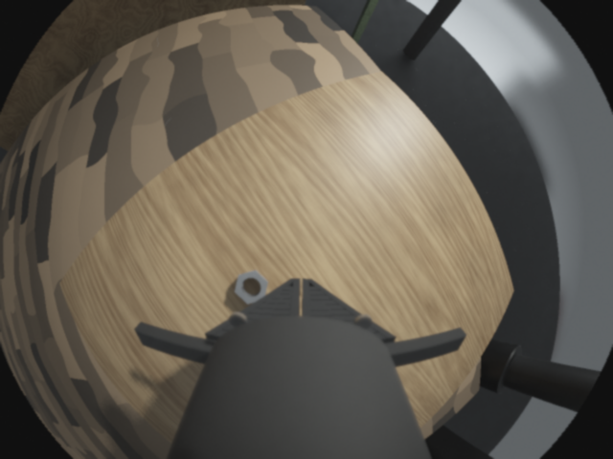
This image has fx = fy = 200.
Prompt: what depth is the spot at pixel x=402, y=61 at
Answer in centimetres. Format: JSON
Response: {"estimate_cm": 115}

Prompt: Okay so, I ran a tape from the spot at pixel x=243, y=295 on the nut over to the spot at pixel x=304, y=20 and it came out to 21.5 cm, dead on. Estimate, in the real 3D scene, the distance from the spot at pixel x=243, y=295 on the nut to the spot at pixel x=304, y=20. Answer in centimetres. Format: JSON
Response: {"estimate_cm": 21.5}

